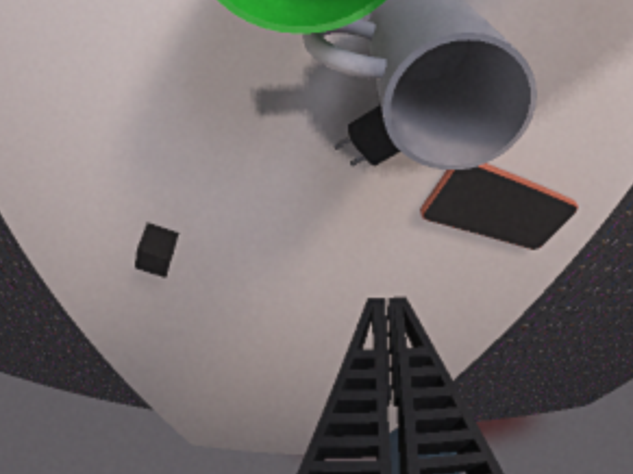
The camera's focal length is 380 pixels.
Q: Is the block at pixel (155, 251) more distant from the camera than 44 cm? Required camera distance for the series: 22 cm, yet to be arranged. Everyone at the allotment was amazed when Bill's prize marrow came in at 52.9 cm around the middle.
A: no
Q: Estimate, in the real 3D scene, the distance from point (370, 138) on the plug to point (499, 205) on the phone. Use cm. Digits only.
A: 14.4
